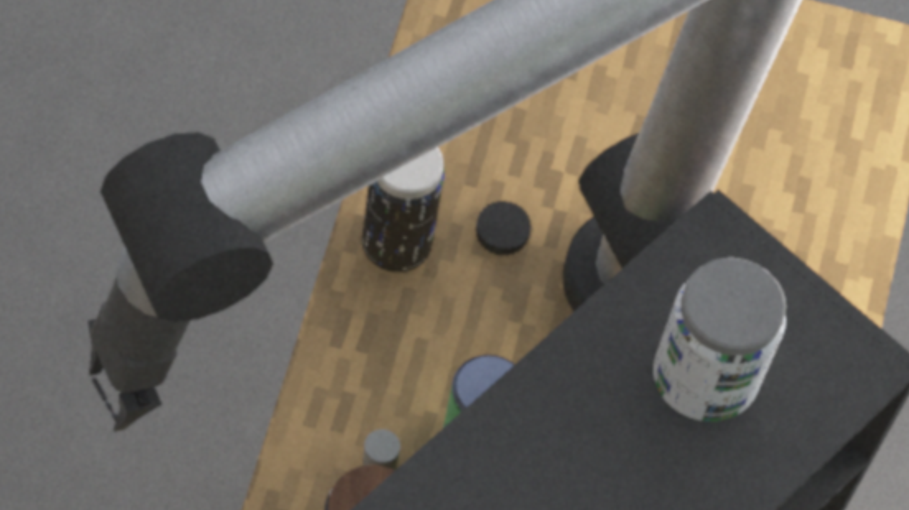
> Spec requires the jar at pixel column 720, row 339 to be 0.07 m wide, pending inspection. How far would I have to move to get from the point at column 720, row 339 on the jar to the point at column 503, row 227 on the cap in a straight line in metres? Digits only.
0.57
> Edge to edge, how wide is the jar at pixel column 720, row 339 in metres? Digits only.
0.08
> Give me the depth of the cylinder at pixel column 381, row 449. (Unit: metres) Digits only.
2.43
